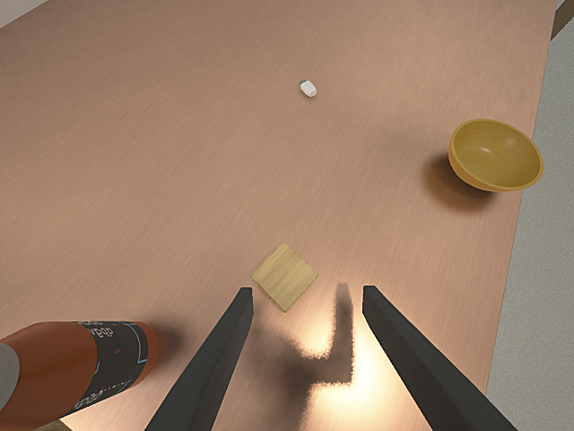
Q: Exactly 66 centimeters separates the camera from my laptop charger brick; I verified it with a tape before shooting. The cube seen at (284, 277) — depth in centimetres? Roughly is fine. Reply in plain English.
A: I'd estimate 17 centimeters.
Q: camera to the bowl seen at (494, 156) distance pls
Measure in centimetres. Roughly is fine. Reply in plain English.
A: The bowl seen at (494, 156) sits about 25 centimeters away.
